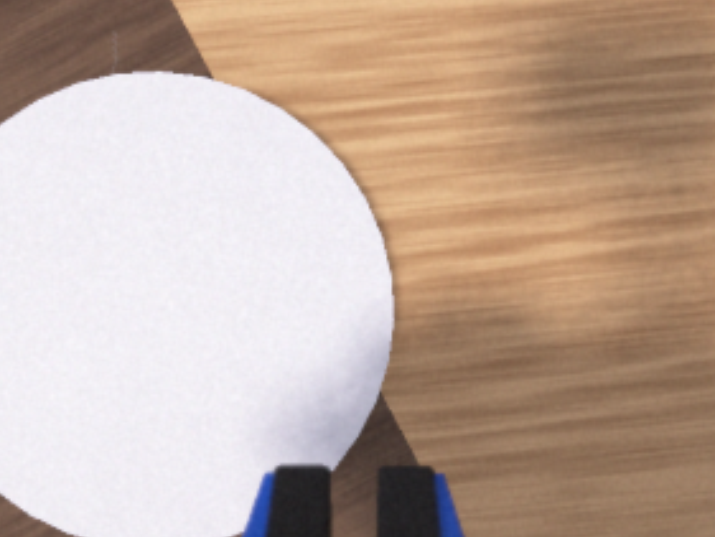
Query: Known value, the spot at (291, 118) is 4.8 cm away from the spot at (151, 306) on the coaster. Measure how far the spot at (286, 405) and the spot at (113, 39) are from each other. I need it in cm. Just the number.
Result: 8.4
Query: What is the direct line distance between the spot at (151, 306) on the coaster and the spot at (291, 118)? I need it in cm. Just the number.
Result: 4.8
